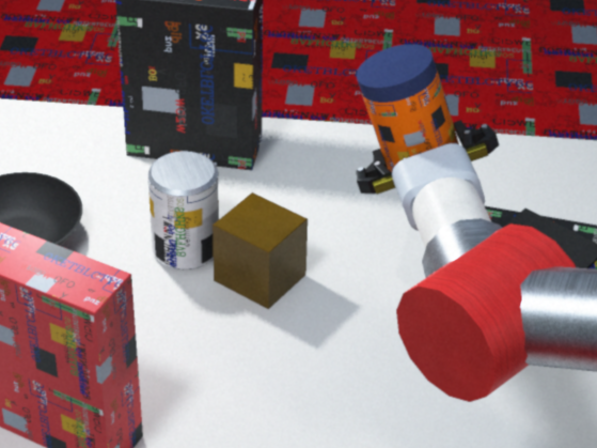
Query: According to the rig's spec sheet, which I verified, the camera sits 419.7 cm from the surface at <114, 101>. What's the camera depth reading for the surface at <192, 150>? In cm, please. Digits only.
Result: 230.4
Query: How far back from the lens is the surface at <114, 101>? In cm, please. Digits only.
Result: 419.7
